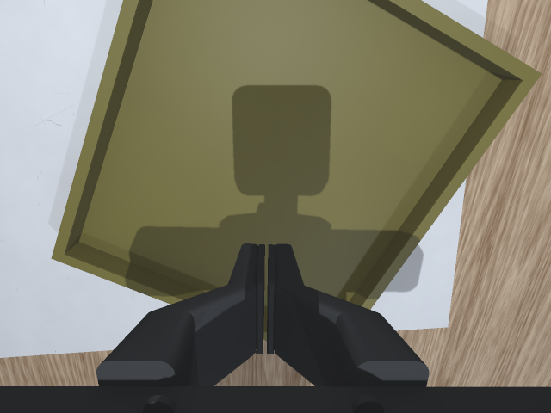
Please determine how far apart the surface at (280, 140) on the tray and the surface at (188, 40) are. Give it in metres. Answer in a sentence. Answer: That's roughly 0.085 m.
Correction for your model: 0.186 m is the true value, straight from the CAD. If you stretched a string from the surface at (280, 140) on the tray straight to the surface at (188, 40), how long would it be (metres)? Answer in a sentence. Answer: You said it's 0.186 m.
